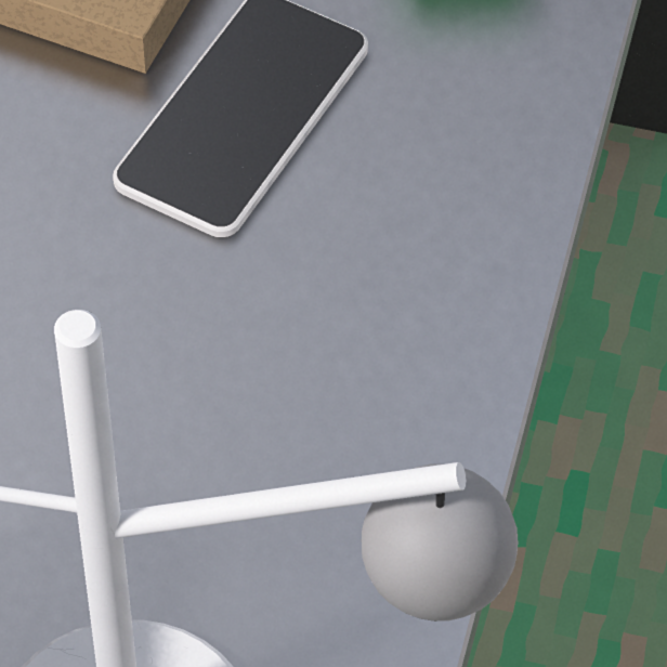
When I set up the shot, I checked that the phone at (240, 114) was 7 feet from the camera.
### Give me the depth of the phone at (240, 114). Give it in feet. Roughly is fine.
7

